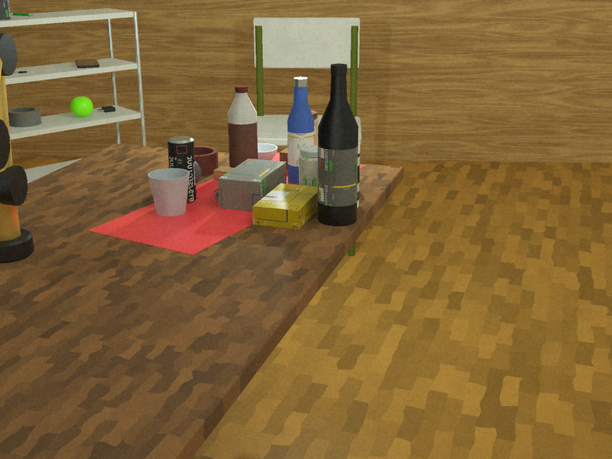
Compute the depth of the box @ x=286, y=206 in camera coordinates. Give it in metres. 1.56
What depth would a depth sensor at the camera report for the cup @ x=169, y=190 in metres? 1.6
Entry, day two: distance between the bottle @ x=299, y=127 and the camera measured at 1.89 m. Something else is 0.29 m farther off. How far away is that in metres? 2.18
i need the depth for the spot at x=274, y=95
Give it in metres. 4.61
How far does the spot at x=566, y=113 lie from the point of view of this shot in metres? 4.56
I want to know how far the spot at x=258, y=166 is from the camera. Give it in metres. 1.84
